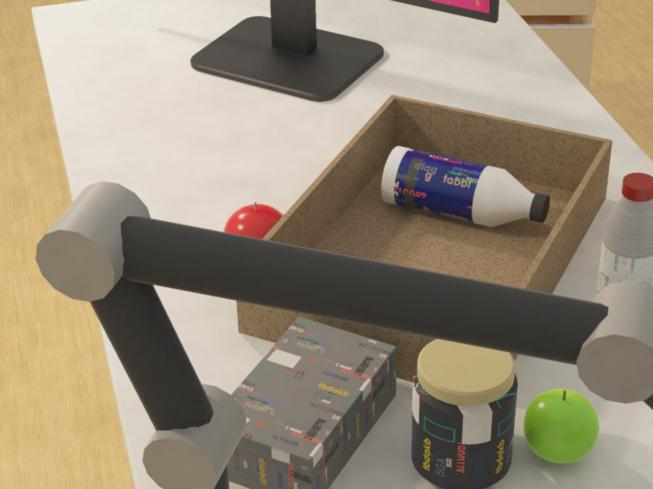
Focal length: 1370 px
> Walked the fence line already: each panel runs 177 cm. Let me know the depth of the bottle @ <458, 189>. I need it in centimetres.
144.9 cm
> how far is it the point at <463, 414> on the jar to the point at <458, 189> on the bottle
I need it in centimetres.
40.2 cm
